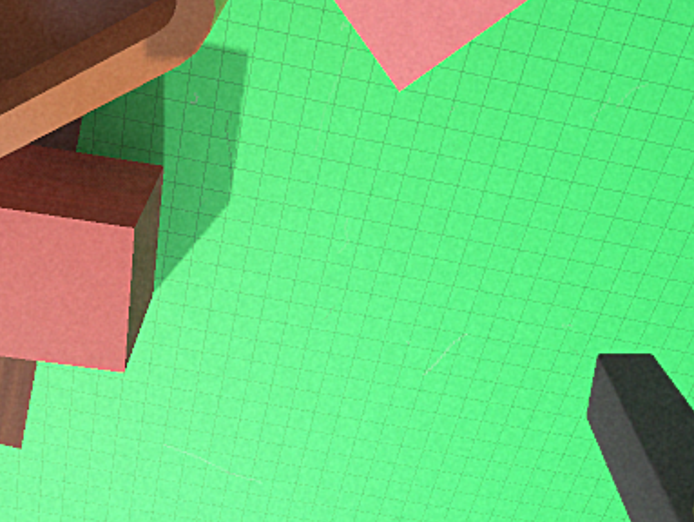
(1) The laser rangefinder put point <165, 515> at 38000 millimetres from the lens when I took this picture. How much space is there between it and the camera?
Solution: I think there's been a mix-up: it looks like 308 millimetres, not 38000 millimetres.
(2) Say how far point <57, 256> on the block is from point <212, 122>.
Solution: About 61 millimetres.
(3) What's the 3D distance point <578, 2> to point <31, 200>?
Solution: About 153 millimetres.
